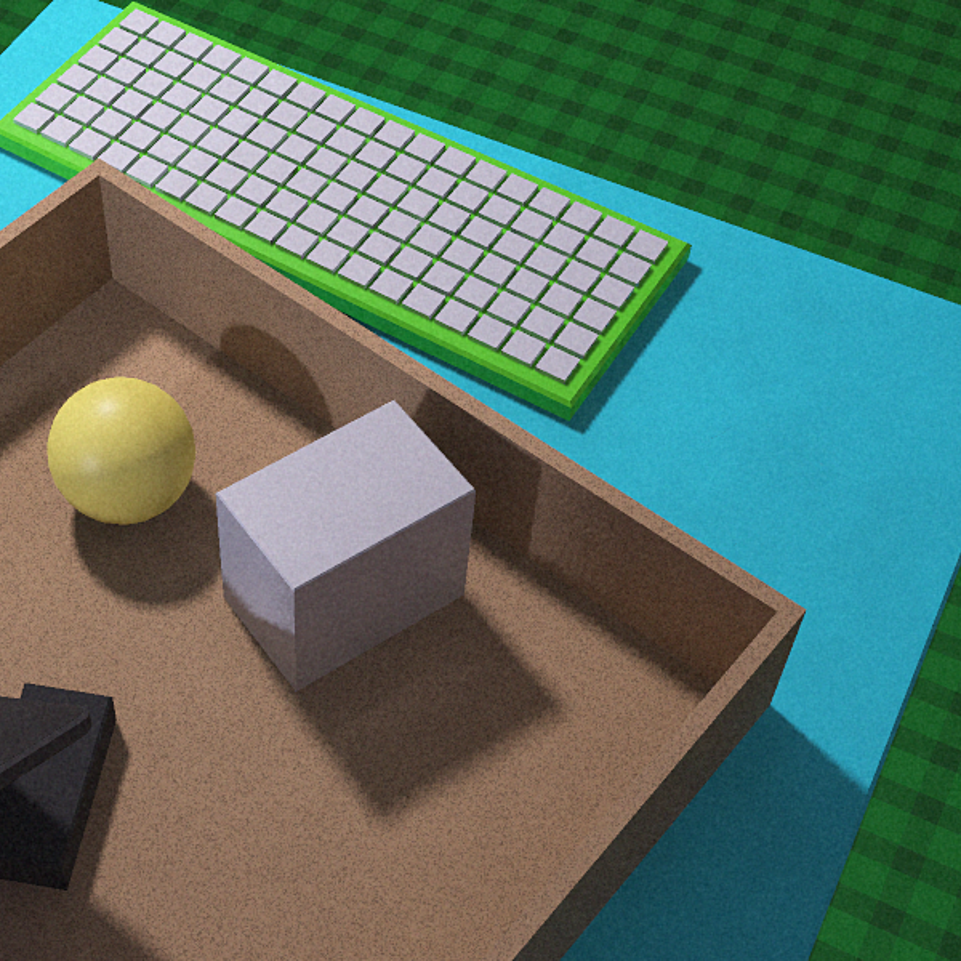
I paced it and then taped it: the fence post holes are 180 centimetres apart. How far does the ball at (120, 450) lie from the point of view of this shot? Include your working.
Physical size ≈ 6.4 cm
Endpoints: (48, 451), (194, 451)
Size in the image = 194 - 48 = 146 px
Focal length ≈ 1840 px
Distance = focal length · physical size / size in the image = 1840 · 6.4 / 146 = 80.7 cm
